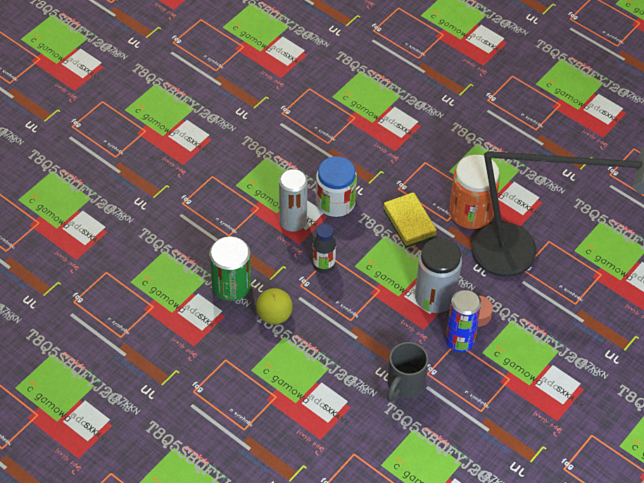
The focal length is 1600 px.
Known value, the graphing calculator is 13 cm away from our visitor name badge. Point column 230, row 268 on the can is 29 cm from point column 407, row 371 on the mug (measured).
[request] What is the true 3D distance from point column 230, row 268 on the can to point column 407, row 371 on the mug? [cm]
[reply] 29cm
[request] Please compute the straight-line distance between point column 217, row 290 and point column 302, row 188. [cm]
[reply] ~19cm
